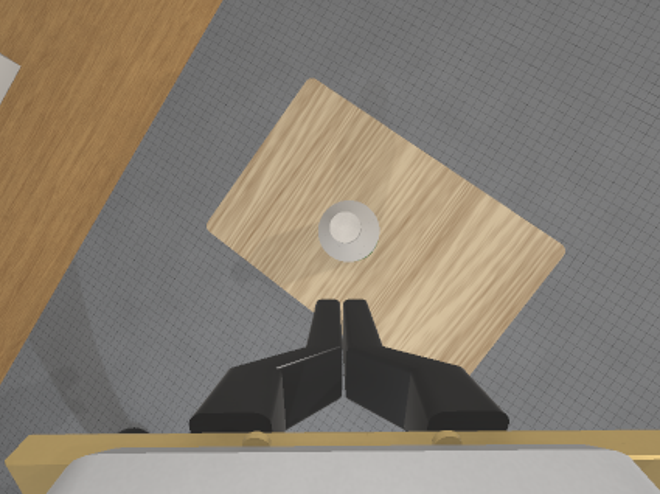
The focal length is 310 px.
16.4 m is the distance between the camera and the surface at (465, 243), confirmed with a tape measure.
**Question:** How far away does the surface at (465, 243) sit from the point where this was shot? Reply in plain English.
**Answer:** That 16.4 m doesn't fit this picture. I'd estimate 16.4 inches.

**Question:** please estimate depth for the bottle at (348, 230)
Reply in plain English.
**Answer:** Close to 11.8 inches.

